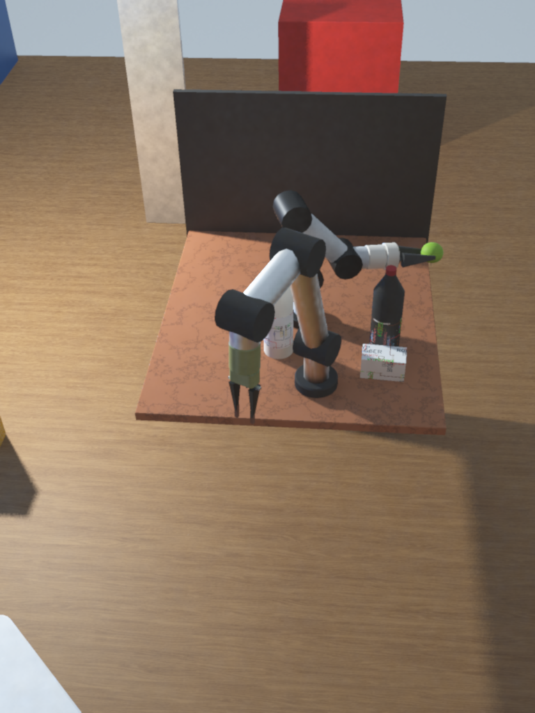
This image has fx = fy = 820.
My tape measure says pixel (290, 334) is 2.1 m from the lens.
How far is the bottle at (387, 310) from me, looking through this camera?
2 m.

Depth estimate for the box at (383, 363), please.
It's 2 m away.

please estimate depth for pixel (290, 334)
2.1 m, going by the figure you gave.

